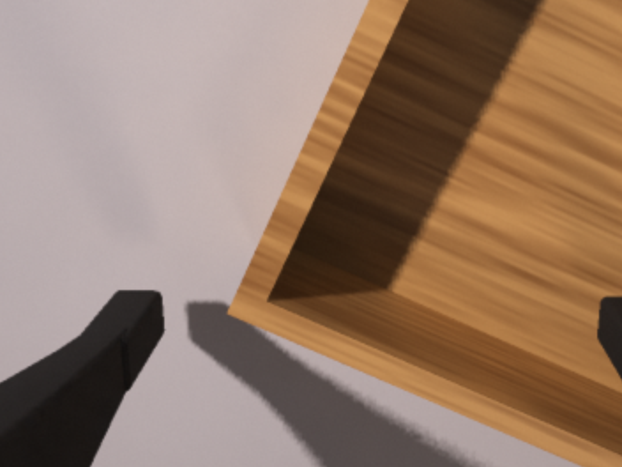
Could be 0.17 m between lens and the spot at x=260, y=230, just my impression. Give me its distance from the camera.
The spot at x=260, y=230 sits 0.149 m from the camera.
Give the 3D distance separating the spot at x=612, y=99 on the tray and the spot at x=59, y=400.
The spot at x=612, y=99 on the tray and the spot at x=59, y=400 are 0.102 m apart.
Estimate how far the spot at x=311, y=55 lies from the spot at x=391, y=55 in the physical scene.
As the crow flies, the spot at x=391, y=55 to the spot at x=311, y=55 is 0.015 m.
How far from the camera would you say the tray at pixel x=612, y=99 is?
The z-distance from the camera to the tray at pixel x=612, y=99 is 0.127 m.
